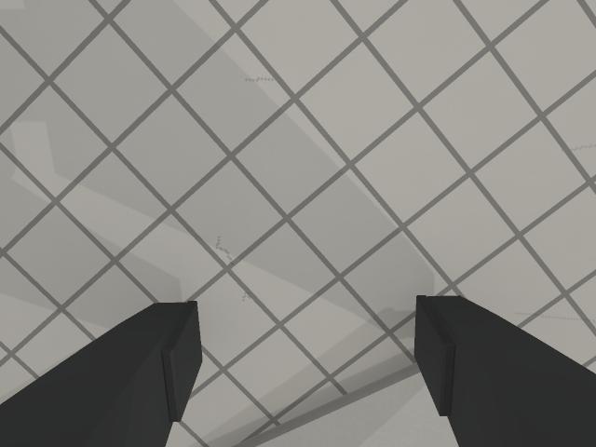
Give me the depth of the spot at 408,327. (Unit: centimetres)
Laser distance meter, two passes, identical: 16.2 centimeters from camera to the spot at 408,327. 16.2 cm.
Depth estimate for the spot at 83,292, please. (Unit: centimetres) 16.2 cm.
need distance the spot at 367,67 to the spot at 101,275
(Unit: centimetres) 11 cm.
